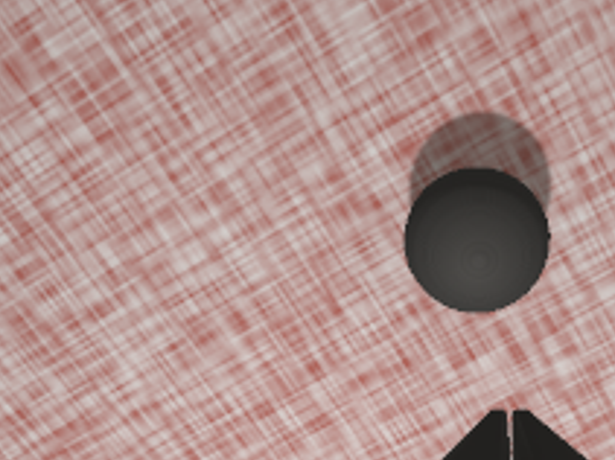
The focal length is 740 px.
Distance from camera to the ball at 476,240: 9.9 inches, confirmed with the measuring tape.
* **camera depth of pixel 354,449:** 13.5 inches.
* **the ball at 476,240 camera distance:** 9.9 inches.
